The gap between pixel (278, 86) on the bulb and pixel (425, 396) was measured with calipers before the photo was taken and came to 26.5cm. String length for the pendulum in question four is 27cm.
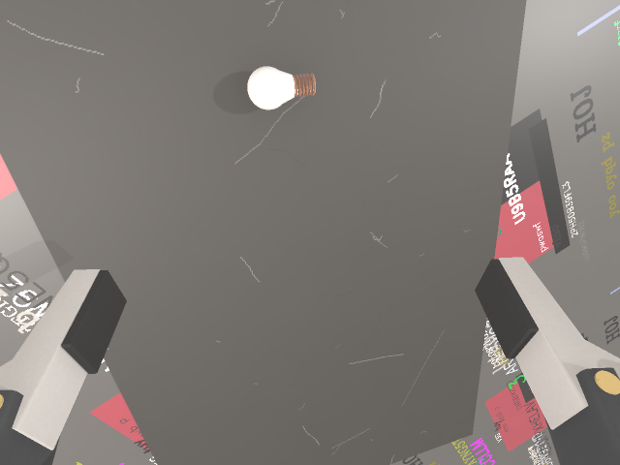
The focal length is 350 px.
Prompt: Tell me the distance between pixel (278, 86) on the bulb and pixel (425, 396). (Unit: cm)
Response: 26.5

